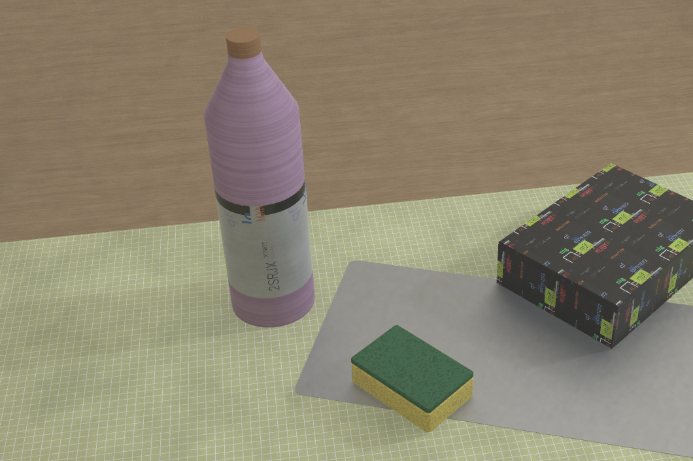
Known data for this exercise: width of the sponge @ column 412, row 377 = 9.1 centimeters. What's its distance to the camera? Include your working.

True span = 9.1 cm (from the question)
Edge pixels: (391, 407), (432, 346)
Span in the image = √((432 - 391)² + (407 - 346)²) = 73 px
Focal length ≈ 1060 px
Depth = focal length × true span / span in the image = 1060 × 9.1 / 73 = 132.1 cm
